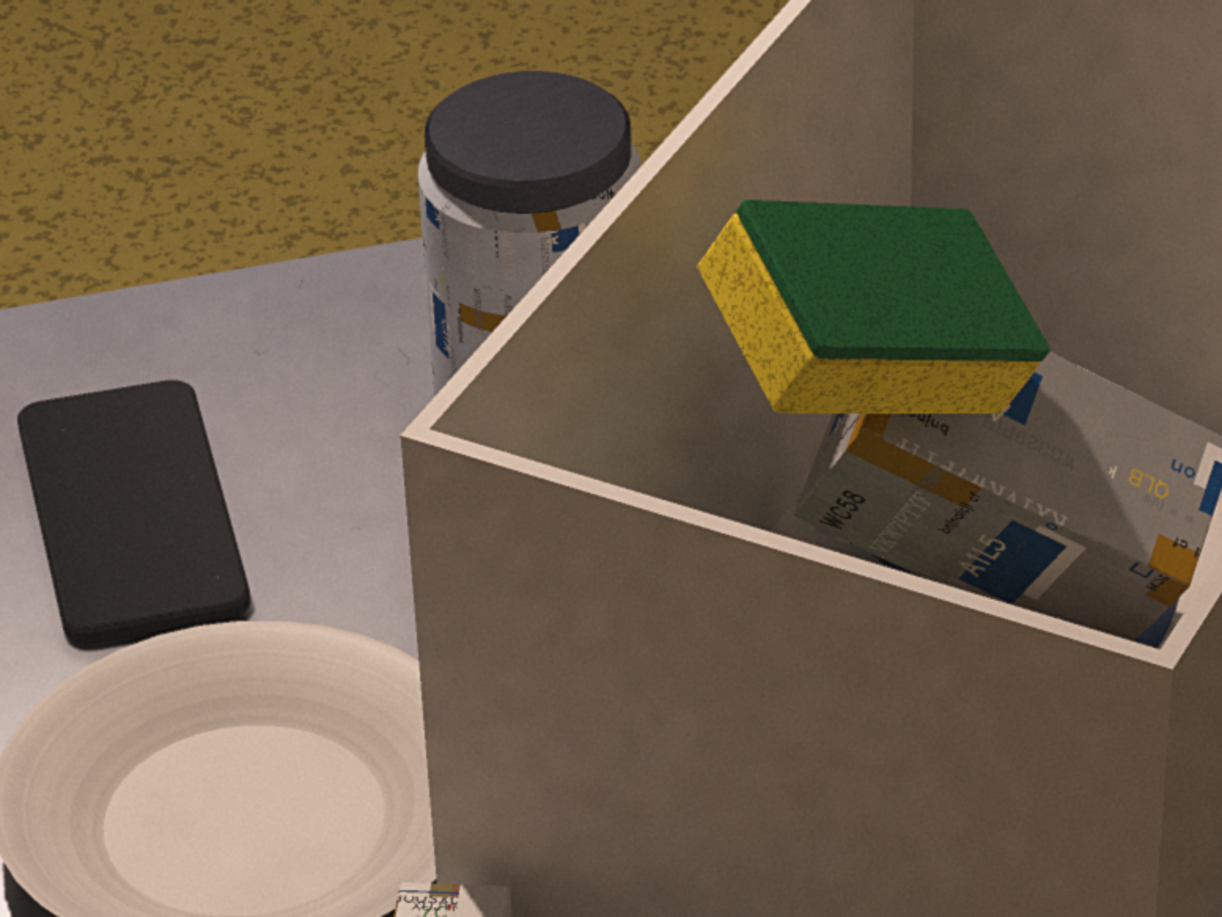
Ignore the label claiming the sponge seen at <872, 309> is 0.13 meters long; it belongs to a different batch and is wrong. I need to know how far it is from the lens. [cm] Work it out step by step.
True size: about 10.8 cm
Edges: (717, 306), (1024, 306)
Size in the image = 1024 - 717 = 307 px
Focal length: about 4330 px
Depth = focal length * true size / size in the image = 4330 * 10.8 / 307 = 152.3 cm
